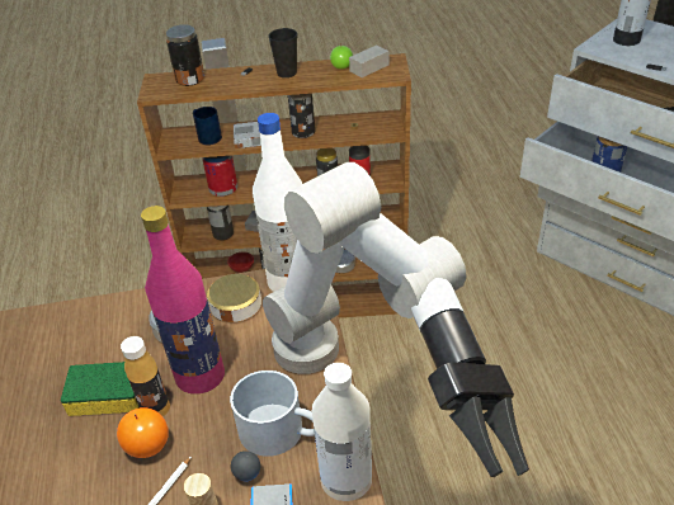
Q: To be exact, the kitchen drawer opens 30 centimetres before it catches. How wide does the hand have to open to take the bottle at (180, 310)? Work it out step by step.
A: Depth ≈ 99.1 cm
Endpoints: (152, 307), (205, 290)
Apparent size = √((205 − 152)² + (307 − 290)²) = 56 px
Focal length ≈ 750 px
Actual size = depth × apparent size / focal length = 99.1 × 56 / 750 = 7.4 cm
